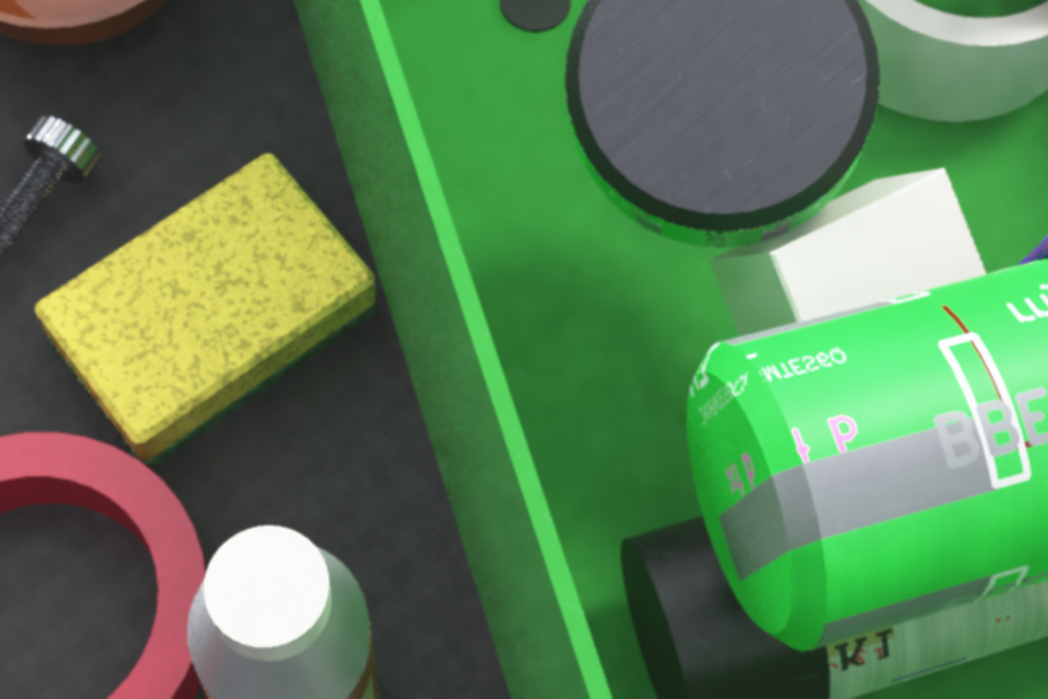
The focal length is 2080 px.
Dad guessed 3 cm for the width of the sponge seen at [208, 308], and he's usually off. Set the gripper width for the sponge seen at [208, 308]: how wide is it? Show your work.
Distance: about 64.6 cm
Endpoints: (154, 227), (266, 387)
Size in the image = sqrt((266 - 154)^2 + (387 - 227)^2) = 195 px
Real size = distance * size in the image / focal length = 64.6 * 195 / 2080 = 6.1 cm
